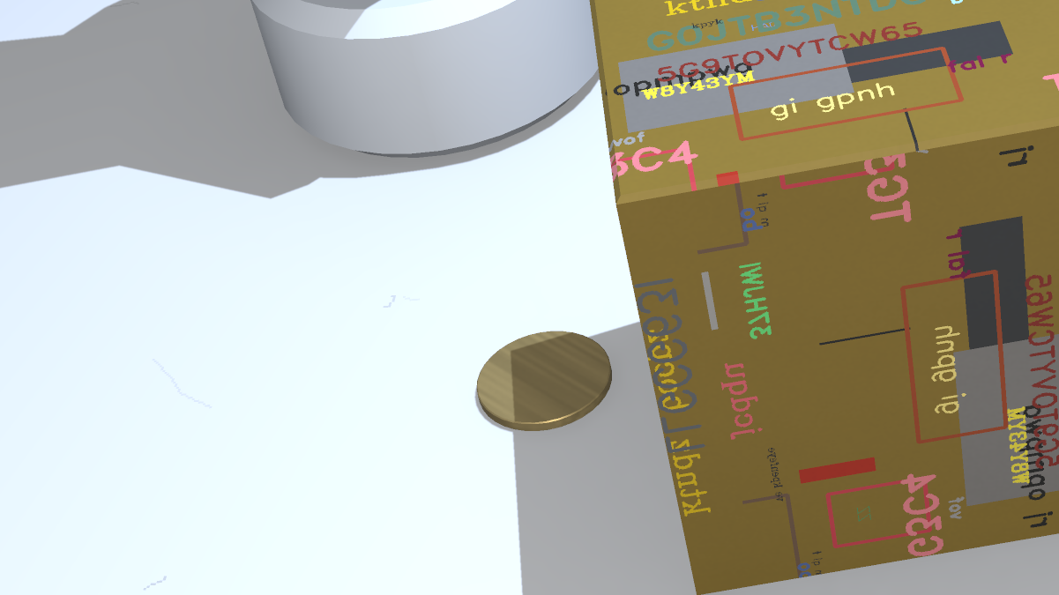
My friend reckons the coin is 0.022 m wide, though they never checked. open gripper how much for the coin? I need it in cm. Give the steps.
Distance from the camera: about 36.4 cm
Edges: (479, 397), (609, 364)
Size in pixels = sqrt((609 - 479)^2 + (397 - 364)^2) = 134 px
Focal length: about 2150 px
Physical size = distance from the camera * size in pixels / focal length = 36.4 * 134 / 2150 = 2.3 cm
